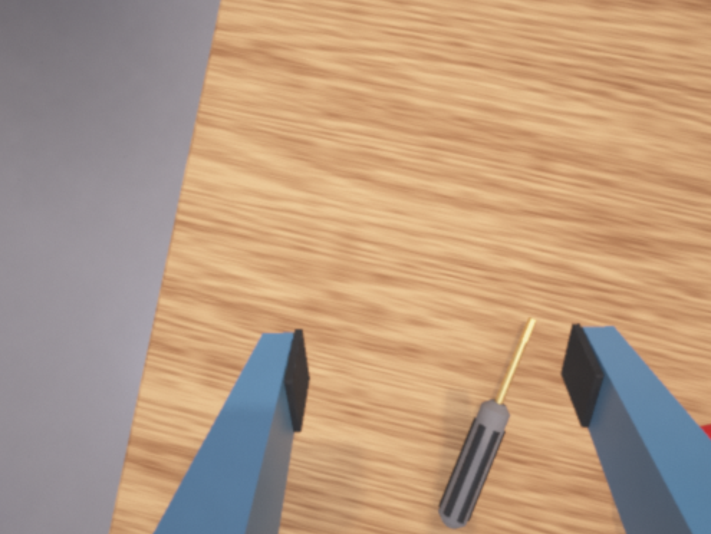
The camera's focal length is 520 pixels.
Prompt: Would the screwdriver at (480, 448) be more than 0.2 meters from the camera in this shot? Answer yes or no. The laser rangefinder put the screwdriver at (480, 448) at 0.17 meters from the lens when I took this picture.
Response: no

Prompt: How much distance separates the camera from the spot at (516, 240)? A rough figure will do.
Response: roughly 0.18 meters

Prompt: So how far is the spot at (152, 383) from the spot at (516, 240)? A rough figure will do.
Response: roughly 0.14 meters

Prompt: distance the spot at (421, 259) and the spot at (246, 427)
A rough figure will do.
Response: roughly 0.11 meters

